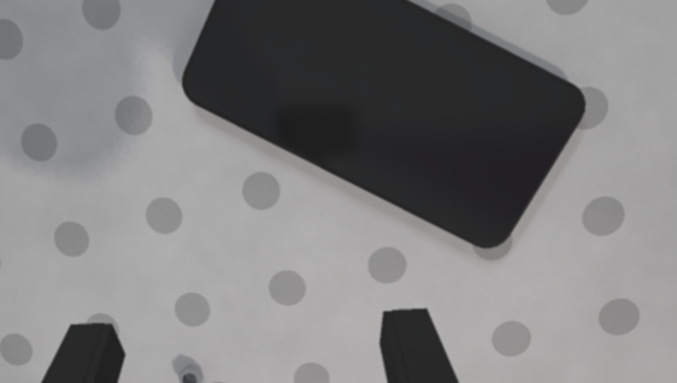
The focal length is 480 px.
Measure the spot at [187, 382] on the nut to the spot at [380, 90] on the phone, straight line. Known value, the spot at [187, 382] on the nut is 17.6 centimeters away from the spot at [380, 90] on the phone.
17.6 centimeters
